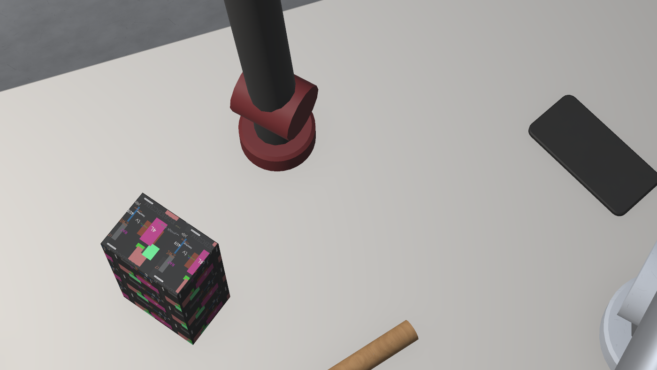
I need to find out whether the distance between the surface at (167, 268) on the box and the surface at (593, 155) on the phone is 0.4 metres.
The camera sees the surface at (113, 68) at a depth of 1.6 metres.
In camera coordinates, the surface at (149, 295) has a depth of 1.4 metres.
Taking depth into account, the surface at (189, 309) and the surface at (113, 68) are 0.4 metres apart.
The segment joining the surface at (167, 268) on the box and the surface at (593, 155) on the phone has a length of 0.5 metres.
